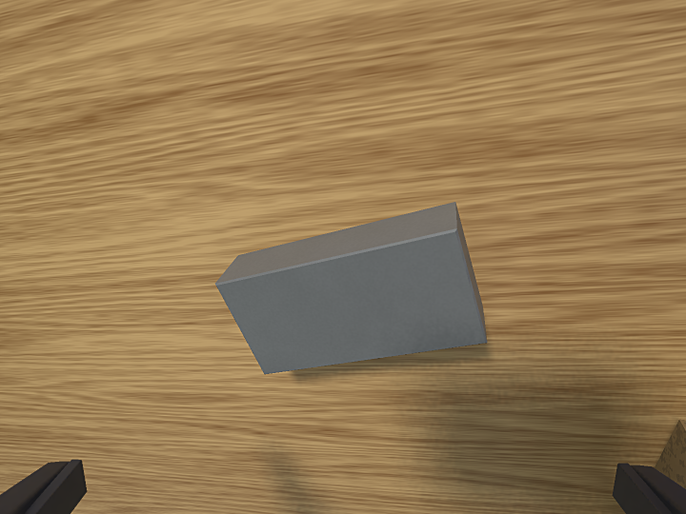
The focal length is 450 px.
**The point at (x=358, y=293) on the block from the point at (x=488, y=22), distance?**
Roughly 2.7 in

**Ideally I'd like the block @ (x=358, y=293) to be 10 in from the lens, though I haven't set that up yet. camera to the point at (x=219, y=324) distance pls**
Roughly 6.2 in

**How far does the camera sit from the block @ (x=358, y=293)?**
Roughly 4.7 in

